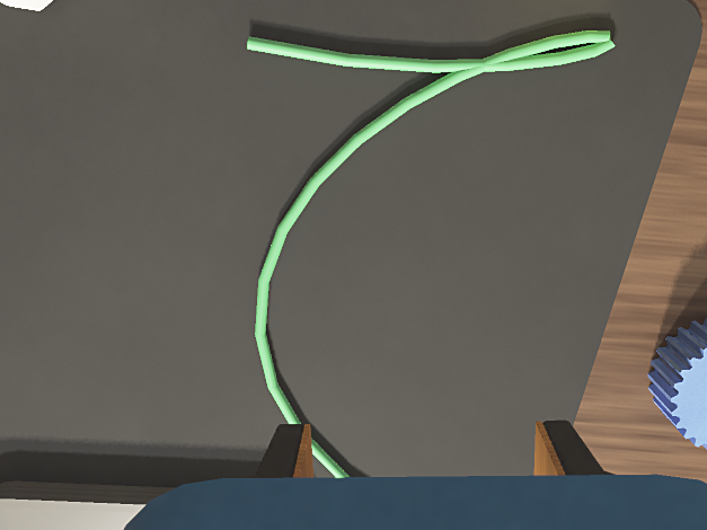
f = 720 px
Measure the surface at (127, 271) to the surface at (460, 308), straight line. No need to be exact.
approx. 0.12 meters
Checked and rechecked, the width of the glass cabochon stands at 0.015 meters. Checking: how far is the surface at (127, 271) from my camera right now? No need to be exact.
approx. 0.26 meters
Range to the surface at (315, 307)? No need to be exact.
approx. 0.26 meters
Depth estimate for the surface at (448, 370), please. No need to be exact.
approx. 0.27 meters
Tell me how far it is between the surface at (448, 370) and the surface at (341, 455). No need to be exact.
approx. 0.05 meters
